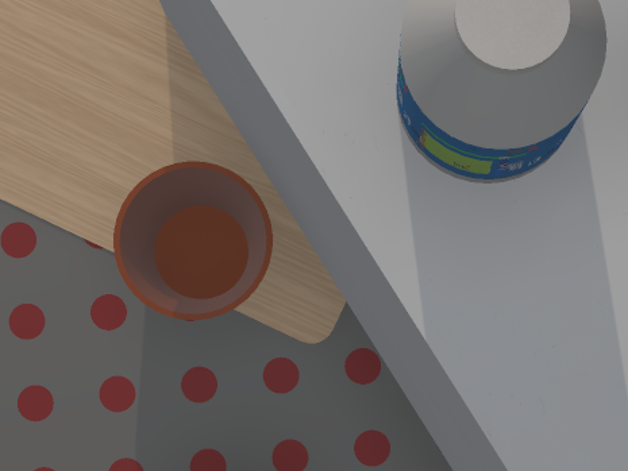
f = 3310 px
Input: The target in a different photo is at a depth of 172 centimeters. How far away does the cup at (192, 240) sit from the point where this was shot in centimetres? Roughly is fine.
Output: 165 centimeters or so.
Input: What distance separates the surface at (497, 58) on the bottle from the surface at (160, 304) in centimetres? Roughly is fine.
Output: Roughly 73 centimeters in a straight line.
